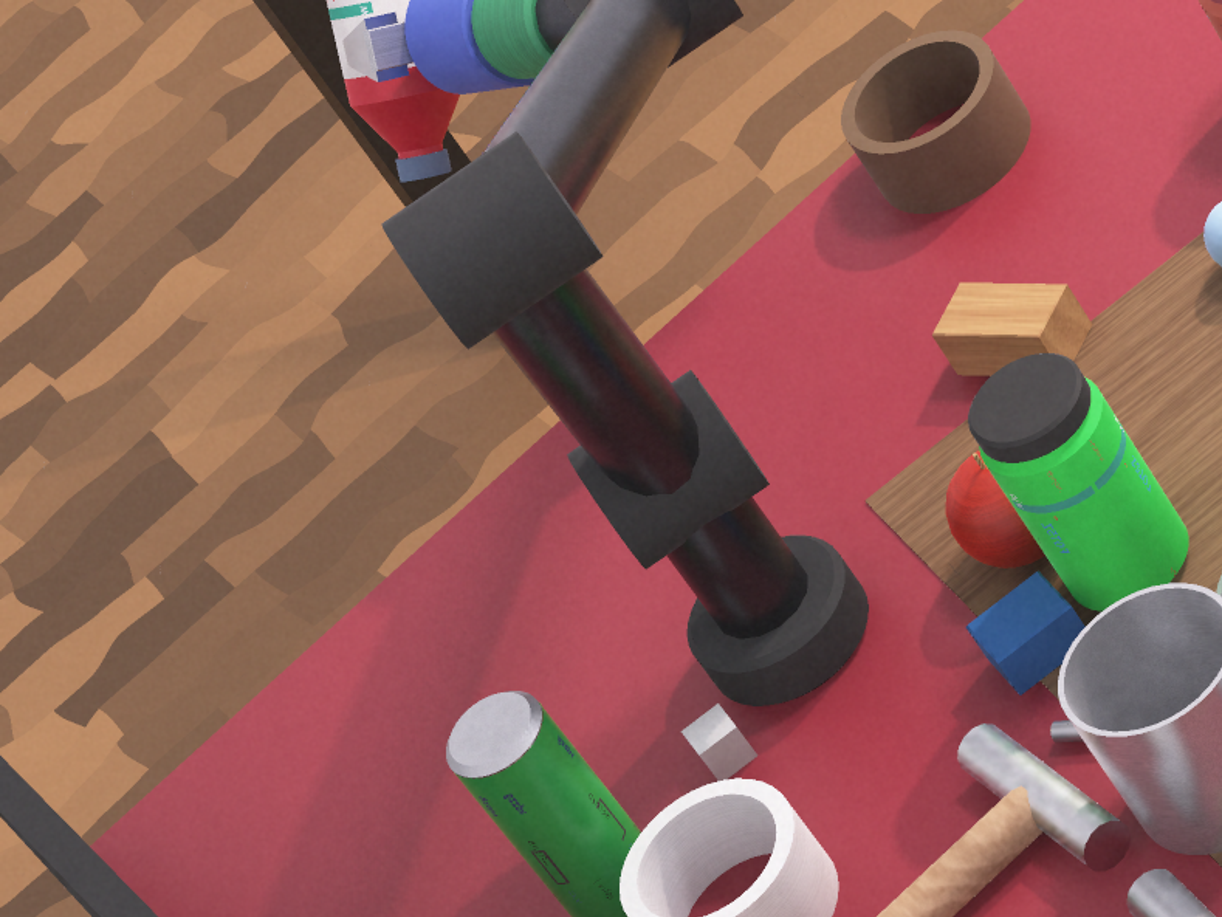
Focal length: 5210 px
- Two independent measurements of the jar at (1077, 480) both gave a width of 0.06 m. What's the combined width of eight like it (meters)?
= 0.48
